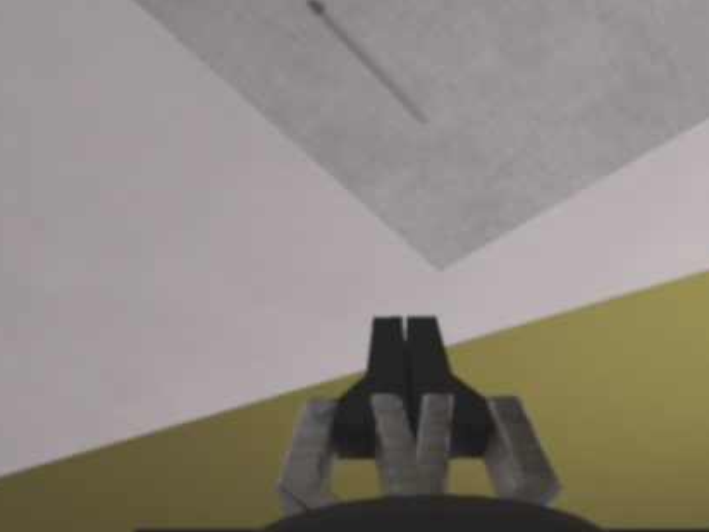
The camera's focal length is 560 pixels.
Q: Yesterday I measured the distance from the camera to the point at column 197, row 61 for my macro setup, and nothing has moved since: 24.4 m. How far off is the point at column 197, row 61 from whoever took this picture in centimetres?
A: It looks closer to 24.4 cm, so I'd double-check that 24.4 m.
